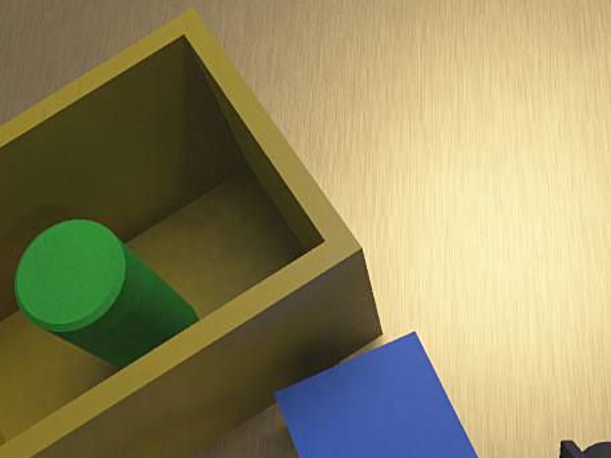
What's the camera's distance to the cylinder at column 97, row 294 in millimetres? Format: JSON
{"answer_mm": 162}
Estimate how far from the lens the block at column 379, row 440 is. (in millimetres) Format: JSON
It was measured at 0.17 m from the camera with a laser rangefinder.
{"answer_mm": 170}
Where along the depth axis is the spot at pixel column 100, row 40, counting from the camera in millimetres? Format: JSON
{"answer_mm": 275}
